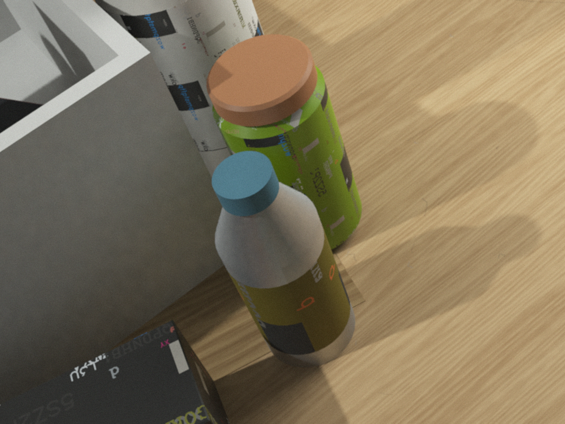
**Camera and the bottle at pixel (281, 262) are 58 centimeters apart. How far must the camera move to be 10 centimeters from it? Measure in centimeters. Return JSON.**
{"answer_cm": 48}

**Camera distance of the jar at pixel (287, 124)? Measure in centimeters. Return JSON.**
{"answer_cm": 63}

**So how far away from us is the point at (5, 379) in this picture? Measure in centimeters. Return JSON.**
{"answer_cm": 69}

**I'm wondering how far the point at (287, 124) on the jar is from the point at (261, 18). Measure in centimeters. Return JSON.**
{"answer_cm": 39}

